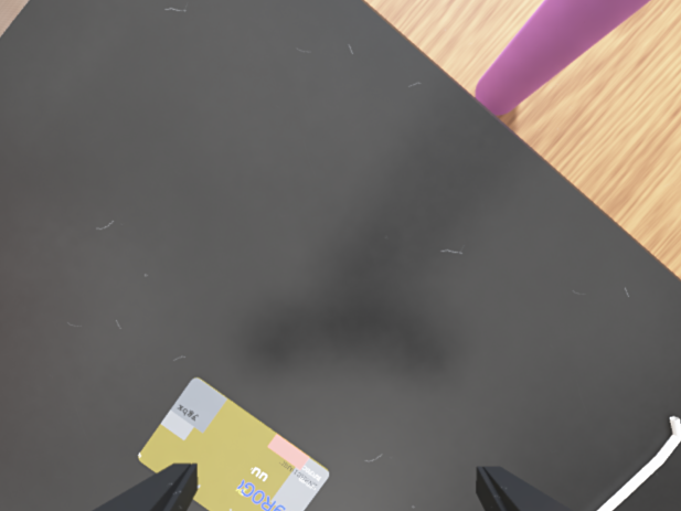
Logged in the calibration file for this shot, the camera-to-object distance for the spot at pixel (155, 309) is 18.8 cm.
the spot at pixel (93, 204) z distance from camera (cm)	18.7
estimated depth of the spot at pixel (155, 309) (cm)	18.8
